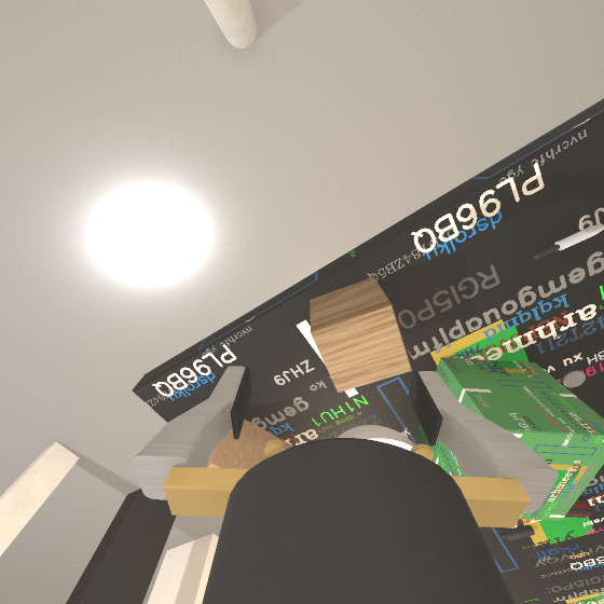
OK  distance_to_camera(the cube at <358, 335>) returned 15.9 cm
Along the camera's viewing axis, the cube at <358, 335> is 15.9 cm out.
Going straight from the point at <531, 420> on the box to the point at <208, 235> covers 79.4 cm.
